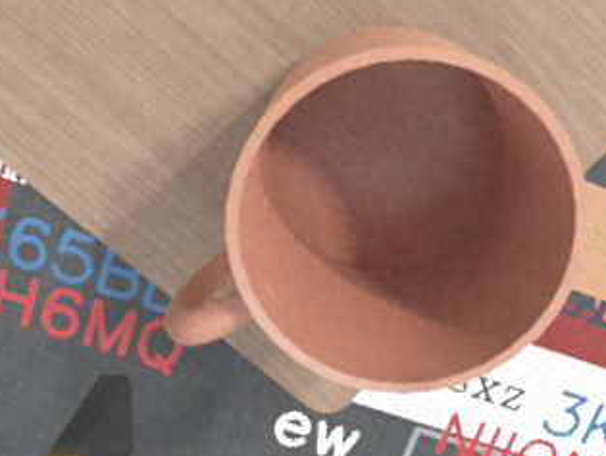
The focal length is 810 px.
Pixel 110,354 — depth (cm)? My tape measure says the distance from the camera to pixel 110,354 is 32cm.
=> 32 centimeters from the camera.
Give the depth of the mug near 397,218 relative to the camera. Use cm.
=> 29.4 centimeters from the camera.
